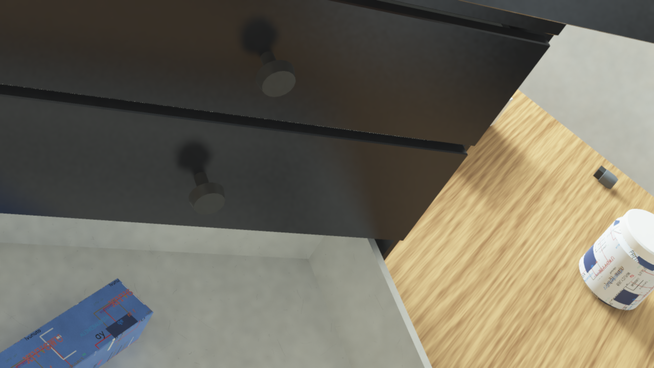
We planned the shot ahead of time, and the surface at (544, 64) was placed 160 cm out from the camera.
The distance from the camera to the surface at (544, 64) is 160 cm.
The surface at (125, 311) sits 79 cm from the camera.
